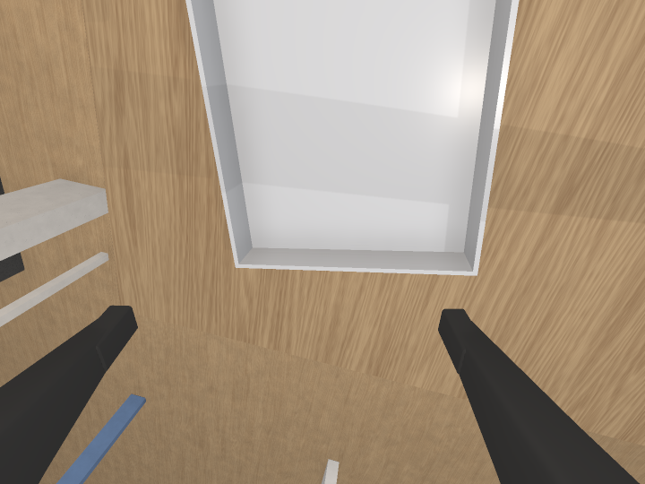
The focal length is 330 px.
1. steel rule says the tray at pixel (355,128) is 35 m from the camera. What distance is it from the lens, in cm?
About 34.8 cm, going by the photo. Is 35 m a typo?
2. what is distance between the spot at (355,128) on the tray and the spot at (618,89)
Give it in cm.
23.8 cm
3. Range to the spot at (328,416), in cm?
179.9 cm
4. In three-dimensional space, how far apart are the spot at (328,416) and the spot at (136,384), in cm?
114.7 cm
